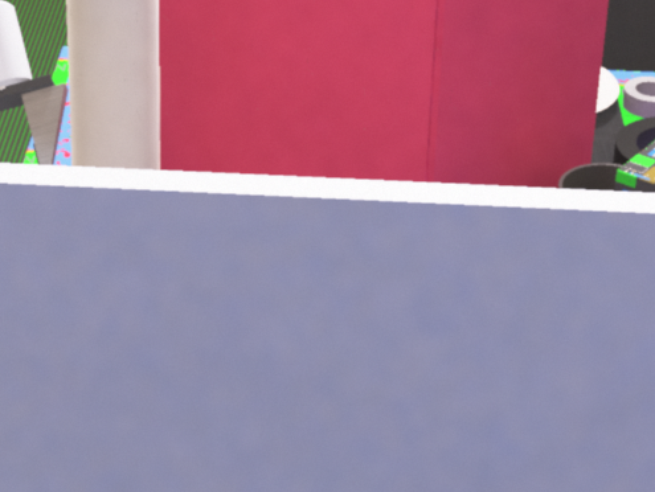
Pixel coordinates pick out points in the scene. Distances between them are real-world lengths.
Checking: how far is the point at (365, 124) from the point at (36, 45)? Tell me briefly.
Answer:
2.6 m
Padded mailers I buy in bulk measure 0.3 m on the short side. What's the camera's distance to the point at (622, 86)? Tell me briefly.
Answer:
Around 2.11 m.
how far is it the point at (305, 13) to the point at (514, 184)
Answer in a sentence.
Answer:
They're about 0.25 m apart.
